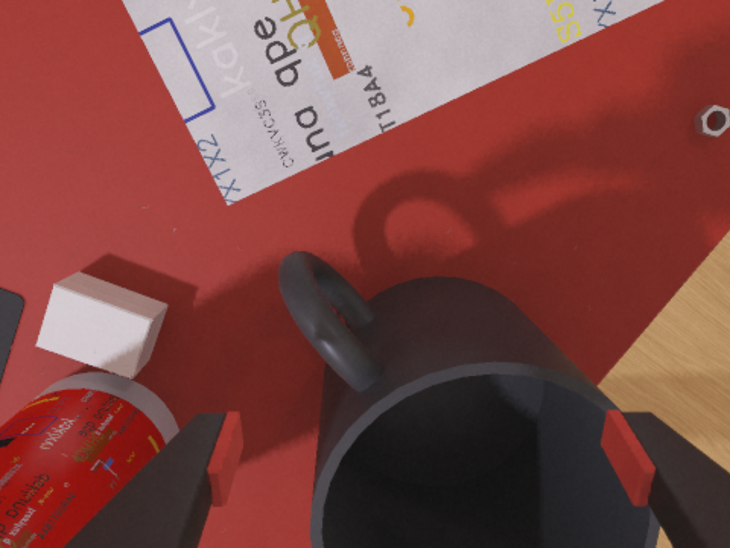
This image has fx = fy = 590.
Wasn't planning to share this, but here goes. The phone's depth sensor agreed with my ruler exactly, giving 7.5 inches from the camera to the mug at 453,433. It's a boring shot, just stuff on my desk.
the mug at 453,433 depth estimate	7.5 inches.
